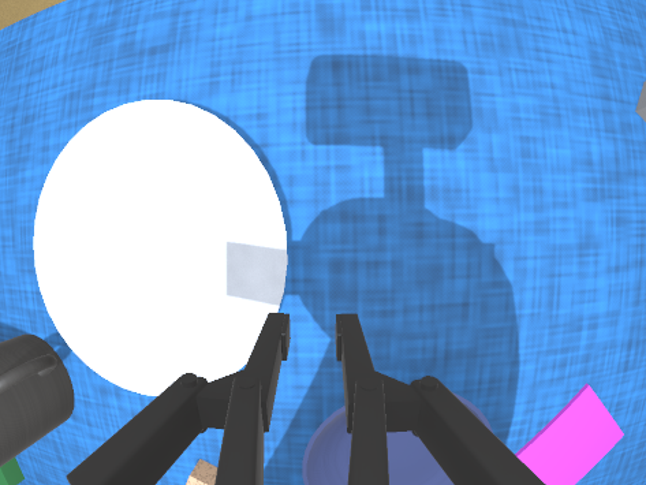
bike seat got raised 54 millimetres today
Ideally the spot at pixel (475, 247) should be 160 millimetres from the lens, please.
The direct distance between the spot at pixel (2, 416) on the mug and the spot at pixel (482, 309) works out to 337 millimetres.
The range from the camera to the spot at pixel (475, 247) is 230 millimetres.
